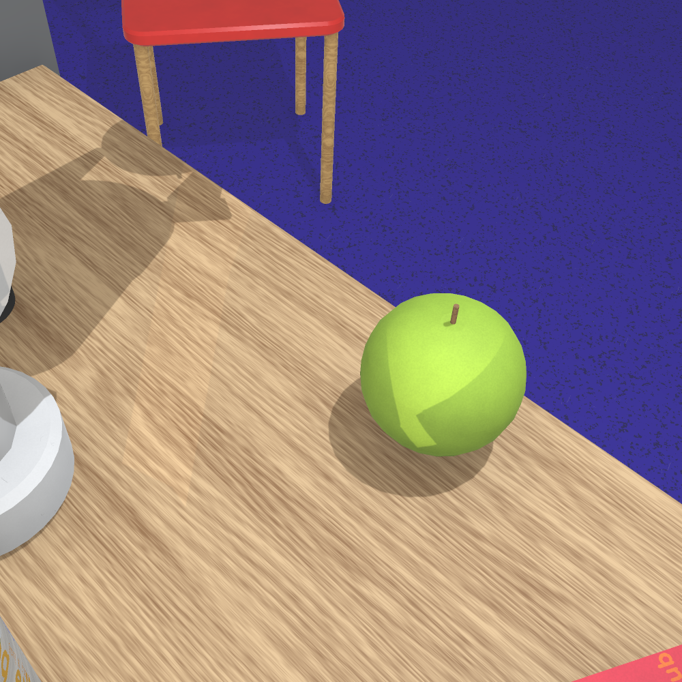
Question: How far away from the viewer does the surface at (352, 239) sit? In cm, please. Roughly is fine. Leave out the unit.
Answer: 192

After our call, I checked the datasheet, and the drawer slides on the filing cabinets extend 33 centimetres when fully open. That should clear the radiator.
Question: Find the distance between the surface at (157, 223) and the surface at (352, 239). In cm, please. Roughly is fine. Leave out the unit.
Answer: 143

